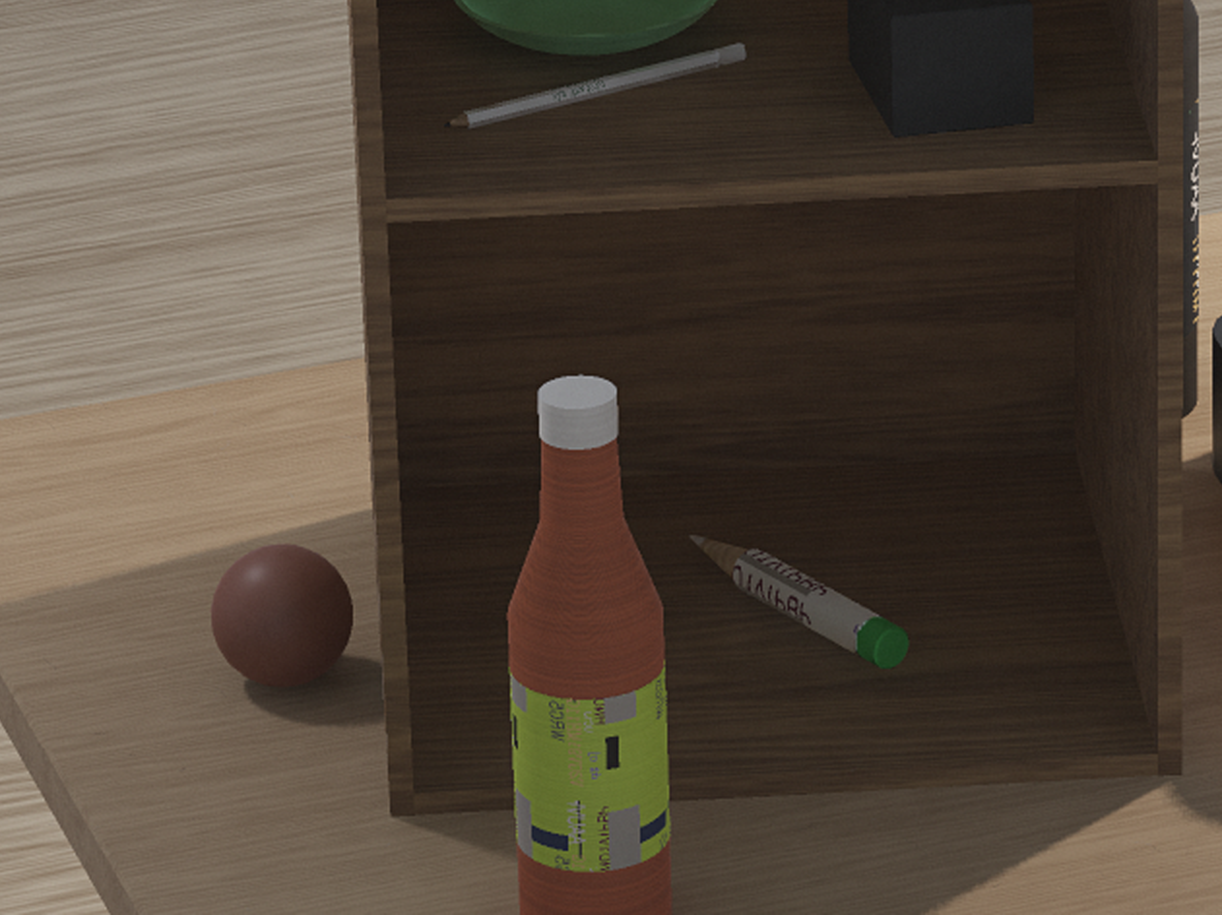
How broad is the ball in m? 0.06m.
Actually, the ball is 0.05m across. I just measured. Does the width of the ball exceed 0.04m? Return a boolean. True
